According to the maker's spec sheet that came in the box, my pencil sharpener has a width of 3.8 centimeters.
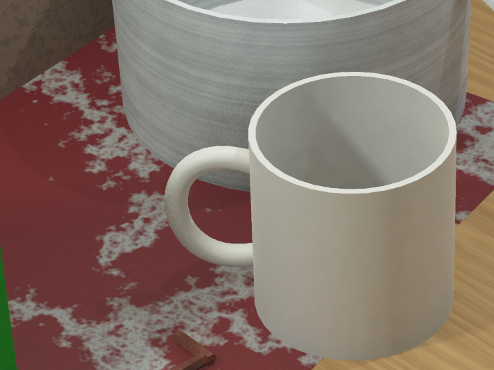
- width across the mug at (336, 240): 12.2 centimeters
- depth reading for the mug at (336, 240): 105.9 centimeters
